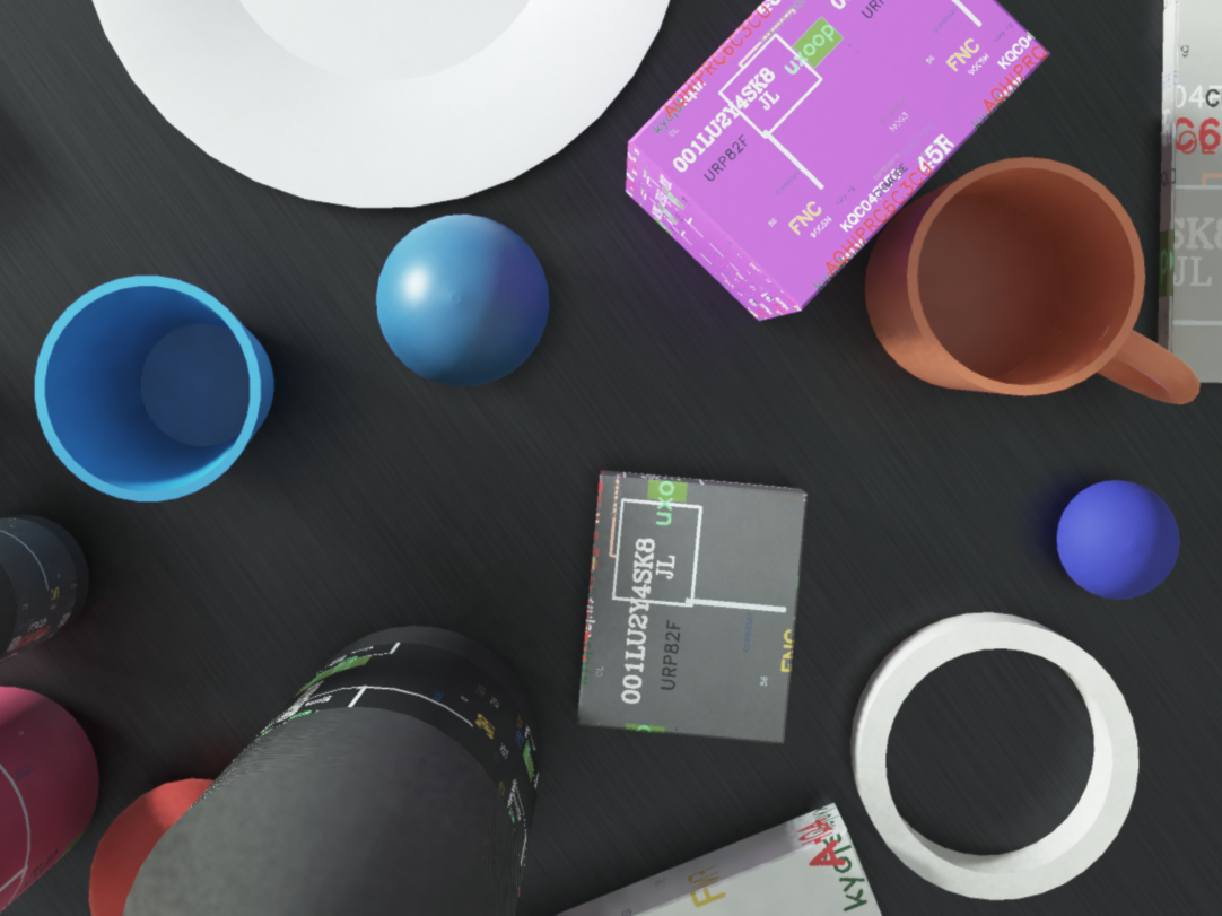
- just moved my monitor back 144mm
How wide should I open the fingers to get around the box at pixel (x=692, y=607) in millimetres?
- 69mm
